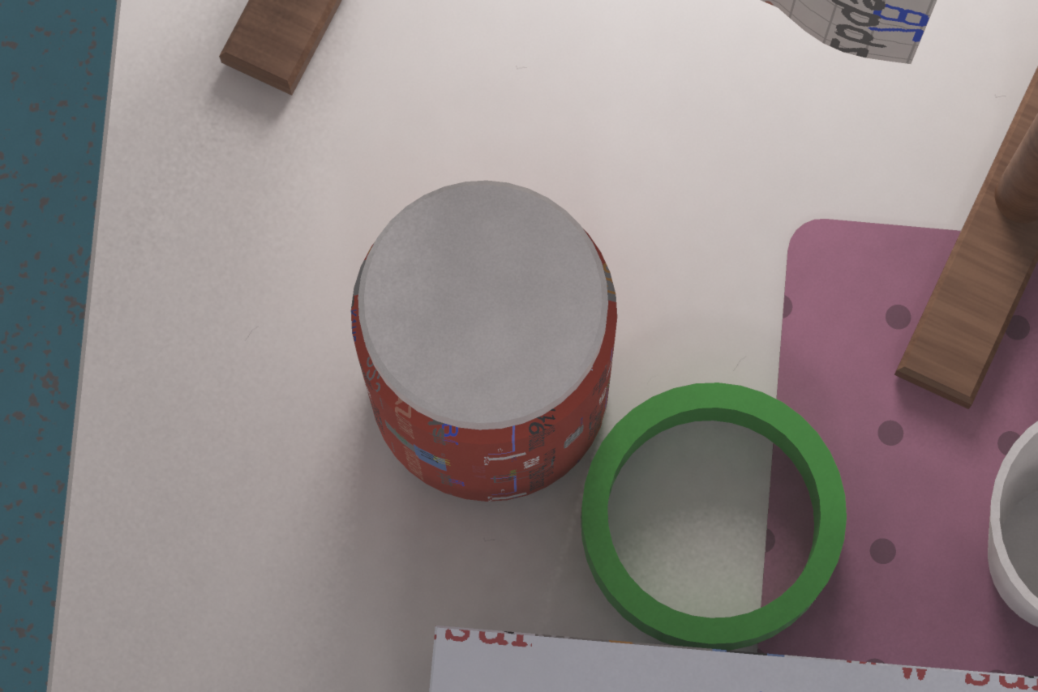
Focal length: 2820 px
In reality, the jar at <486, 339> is 0.086 meters wide.
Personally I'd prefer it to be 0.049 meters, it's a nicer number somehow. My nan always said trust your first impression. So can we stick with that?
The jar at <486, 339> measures 0.086 meters across.
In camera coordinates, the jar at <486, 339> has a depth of 0.907 meters.
